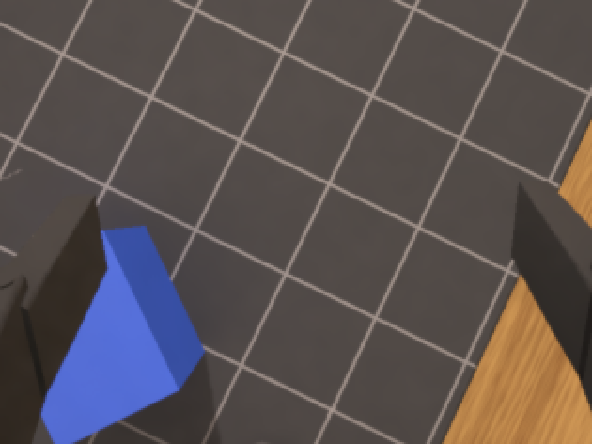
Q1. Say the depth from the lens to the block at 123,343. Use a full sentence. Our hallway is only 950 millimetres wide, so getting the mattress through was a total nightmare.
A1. Measured from the camera, the block at 123,343 is 263 millimetres away.

